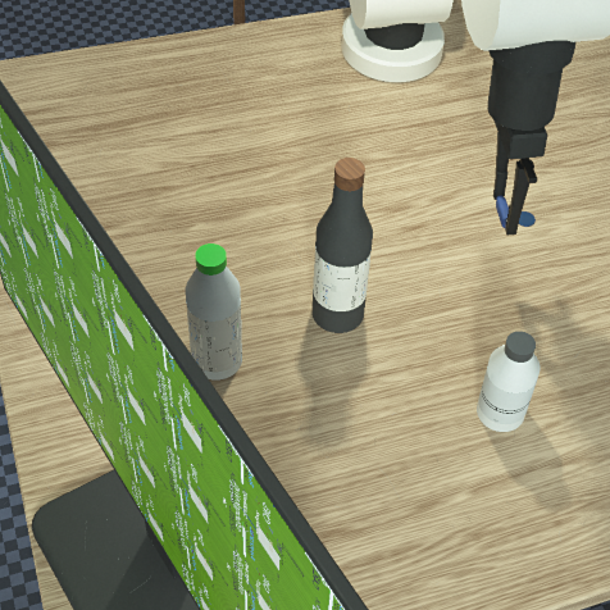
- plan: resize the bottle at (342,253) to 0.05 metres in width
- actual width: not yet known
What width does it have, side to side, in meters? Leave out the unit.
0.058

